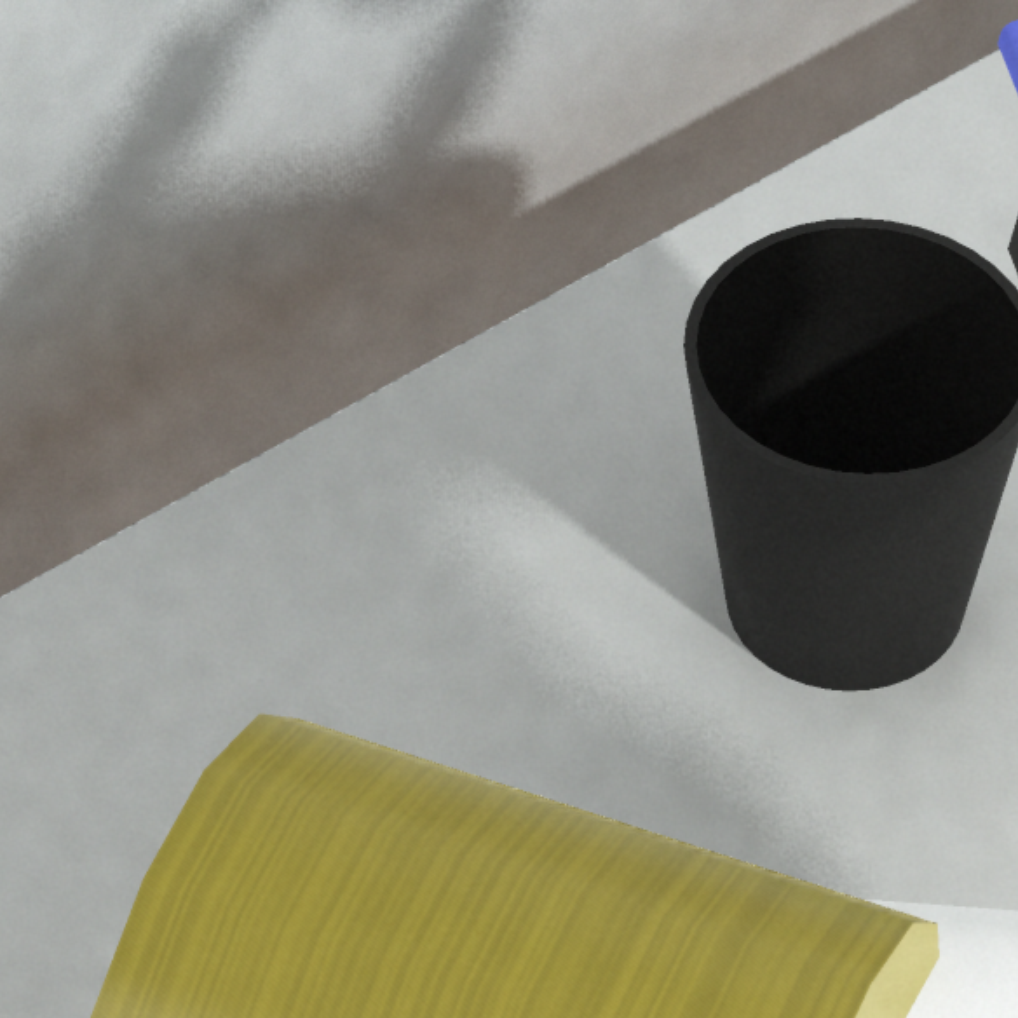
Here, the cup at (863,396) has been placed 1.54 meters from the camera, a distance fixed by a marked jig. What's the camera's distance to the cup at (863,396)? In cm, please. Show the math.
Depth ≈ 154.0 cm (as stated)
No estimate is needed, so the answer is 154.0 cm.
